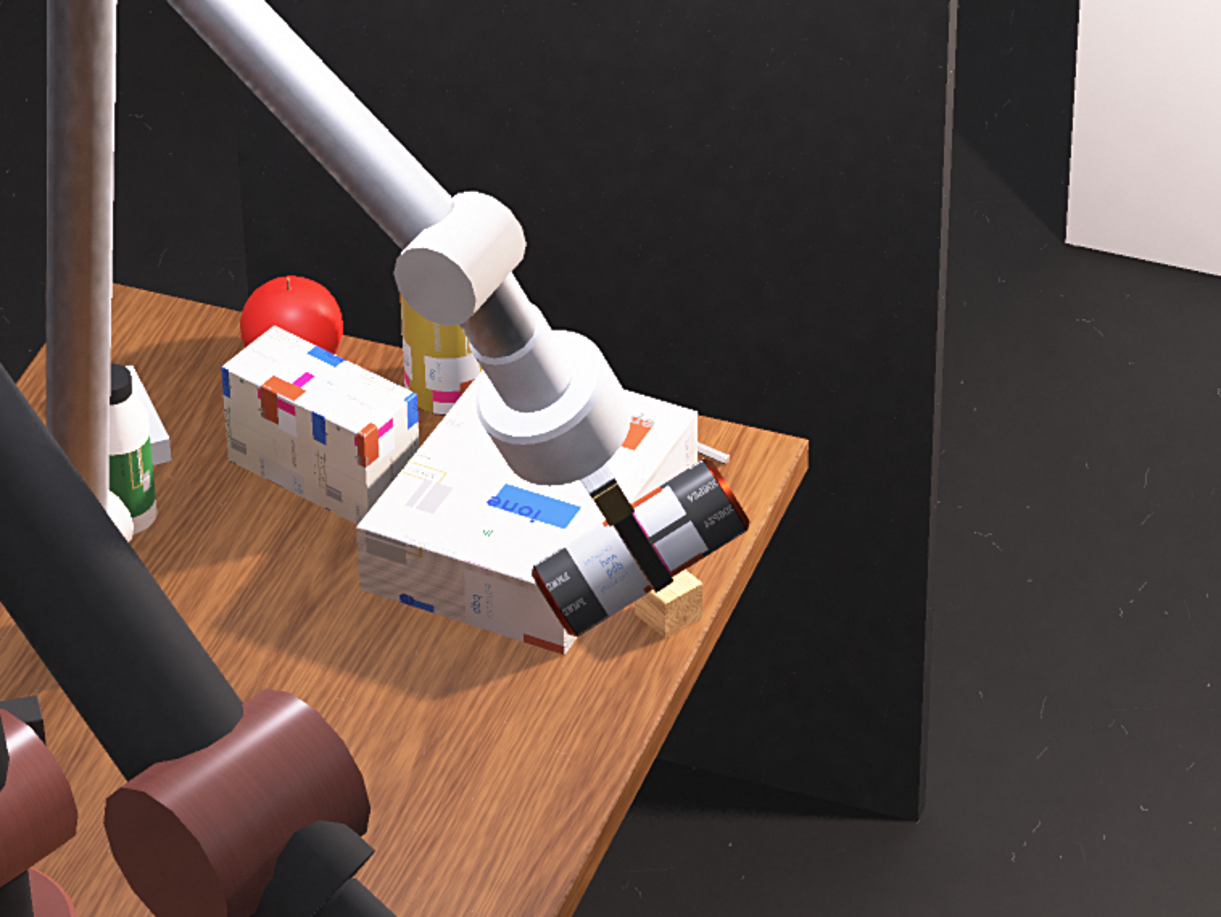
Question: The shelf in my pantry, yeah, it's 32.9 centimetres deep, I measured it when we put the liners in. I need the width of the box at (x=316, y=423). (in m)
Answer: 0.14 m

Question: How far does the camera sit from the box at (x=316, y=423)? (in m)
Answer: 3.6 m

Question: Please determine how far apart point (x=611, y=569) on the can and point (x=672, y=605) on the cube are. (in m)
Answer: 0.34 m

